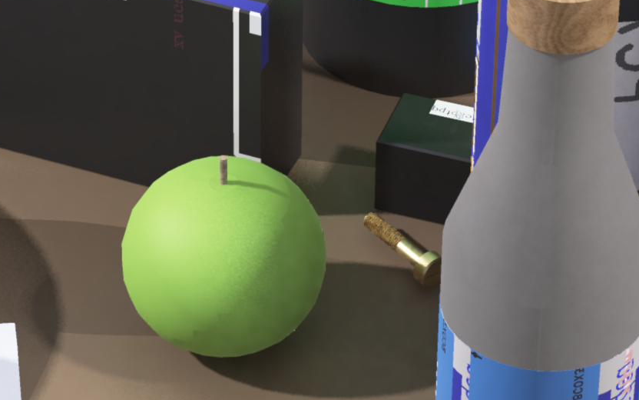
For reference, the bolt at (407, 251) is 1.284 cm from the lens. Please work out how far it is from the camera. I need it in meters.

Roughly 1.284 m. The 1.284 cm figure must have the wrong number or unit.

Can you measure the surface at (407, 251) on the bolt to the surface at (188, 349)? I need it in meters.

~0.091 m

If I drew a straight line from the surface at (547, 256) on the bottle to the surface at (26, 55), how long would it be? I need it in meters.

I get 0.306 m.

